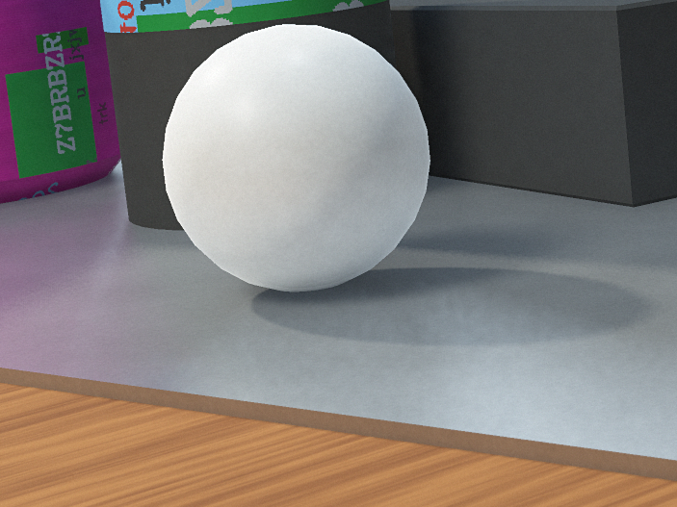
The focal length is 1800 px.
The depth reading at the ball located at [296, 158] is 268 millimetres.
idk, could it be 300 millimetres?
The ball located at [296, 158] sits 268 millimetres from the camera.
